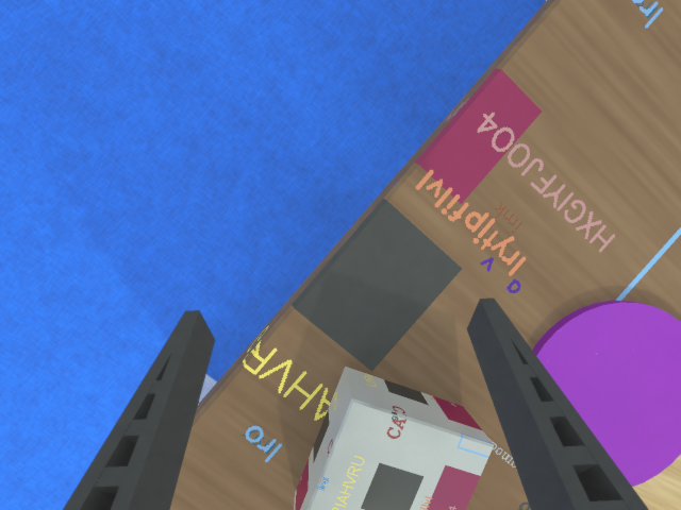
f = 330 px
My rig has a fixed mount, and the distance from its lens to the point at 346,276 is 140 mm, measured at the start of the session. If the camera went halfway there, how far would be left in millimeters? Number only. 70
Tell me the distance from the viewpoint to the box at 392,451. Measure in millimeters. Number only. 120
